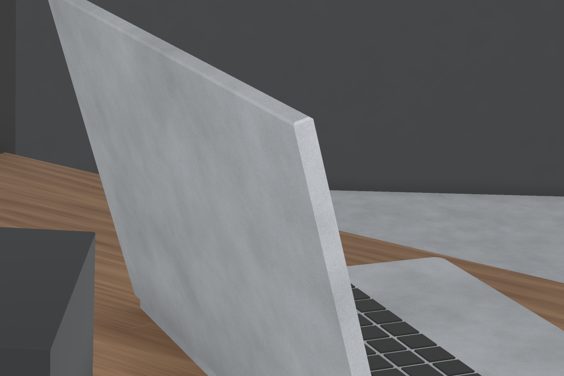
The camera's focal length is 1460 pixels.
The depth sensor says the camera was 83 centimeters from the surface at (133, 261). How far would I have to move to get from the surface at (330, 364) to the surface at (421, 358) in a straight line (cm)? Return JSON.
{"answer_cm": 20.8}

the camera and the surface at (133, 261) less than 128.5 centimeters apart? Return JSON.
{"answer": true}

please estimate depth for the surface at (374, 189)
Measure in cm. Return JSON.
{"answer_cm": 350.8}

